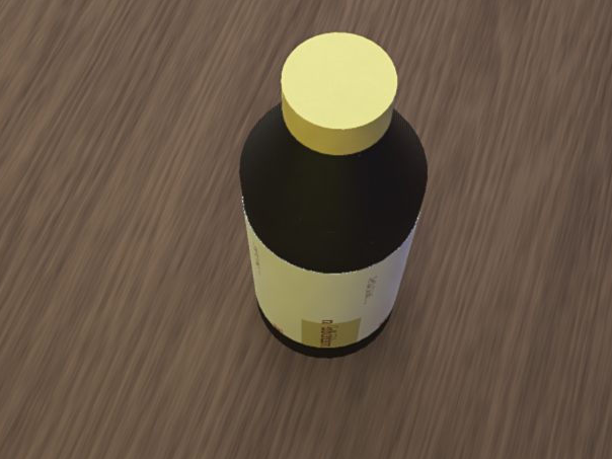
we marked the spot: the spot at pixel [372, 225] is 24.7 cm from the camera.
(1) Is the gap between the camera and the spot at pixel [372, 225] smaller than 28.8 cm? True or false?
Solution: true
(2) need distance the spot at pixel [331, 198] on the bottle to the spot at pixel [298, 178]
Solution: 1.1 cm
